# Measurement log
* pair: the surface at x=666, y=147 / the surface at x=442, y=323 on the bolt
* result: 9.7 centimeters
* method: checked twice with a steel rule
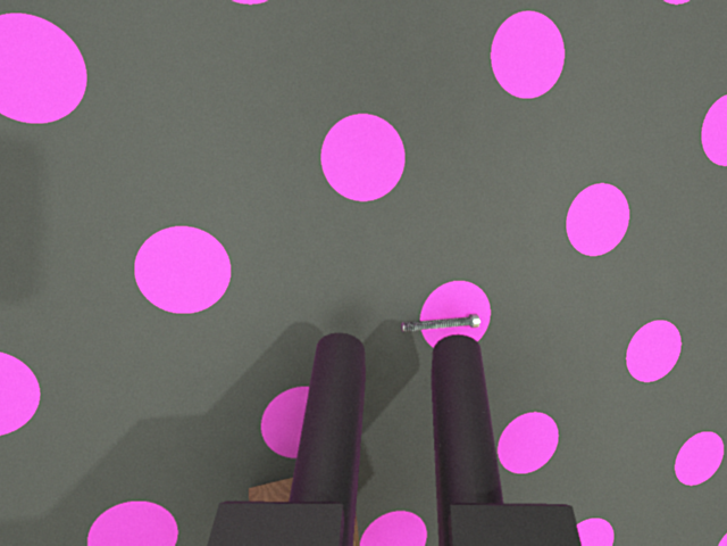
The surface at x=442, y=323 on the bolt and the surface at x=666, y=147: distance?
9.7 centimeters.
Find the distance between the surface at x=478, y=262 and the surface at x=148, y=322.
9.8 centimeters.
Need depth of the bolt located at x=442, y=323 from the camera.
17.1 centimeters.
